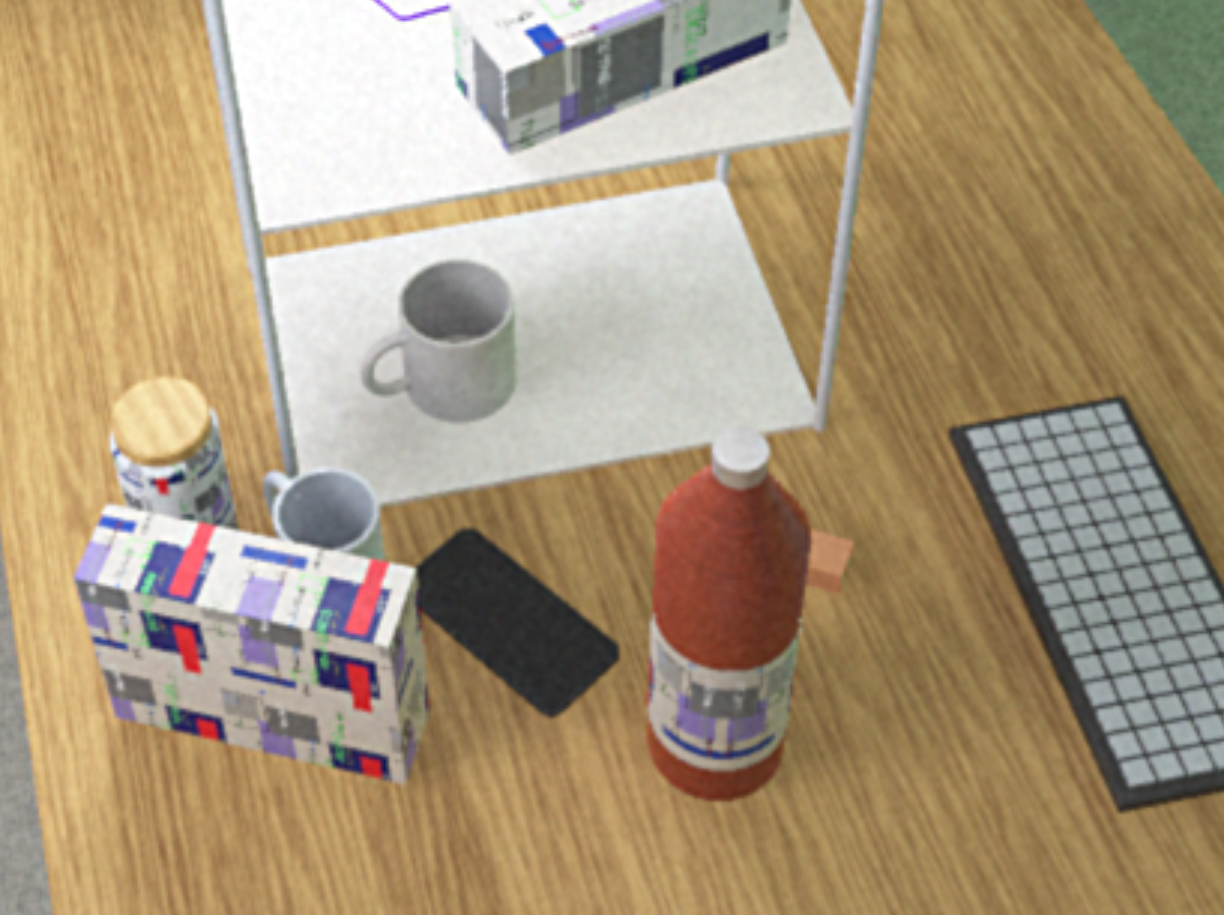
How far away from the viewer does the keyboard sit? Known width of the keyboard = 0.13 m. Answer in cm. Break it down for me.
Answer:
Real span = 13.0 cm (from the question)
Edge pixels: (1043, 641), (1210, 566)
Apparent span = sqrt((1210 - 1043)**2 + (641 - 566)**2) = 183 px
Focal length ~ 2150 px
Depth = focal length * real span / apparent span = 2150 * 13.0 / 183 = 152.7 cm
